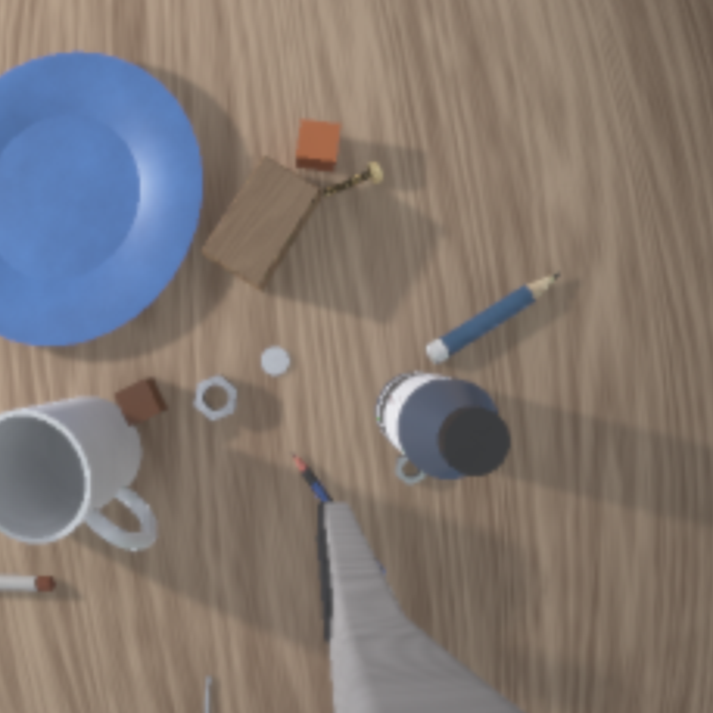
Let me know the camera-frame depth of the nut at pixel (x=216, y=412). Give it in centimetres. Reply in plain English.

The nut at pixel (x=216, y=412) has a depth from the camera of 40.4 centimetres.

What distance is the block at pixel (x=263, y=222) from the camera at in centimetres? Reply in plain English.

Seen from the camera, the block at pixel (x=263, y=222) lies at a depth of 38.2 centimetres.

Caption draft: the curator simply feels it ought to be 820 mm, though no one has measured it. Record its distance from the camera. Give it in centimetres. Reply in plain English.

The camera sees the block at pixel (x=263, y=222) at a depth of 38.2 centimetres.

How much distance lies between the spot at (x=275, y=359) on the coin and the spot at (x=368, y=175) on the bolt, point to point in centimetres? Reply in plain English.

In the real scene, the spot at (x=275, y=359) on the coin and the spot at (x=368, y=175) on the bolt are separated by 13.6 centimetres, point to point.

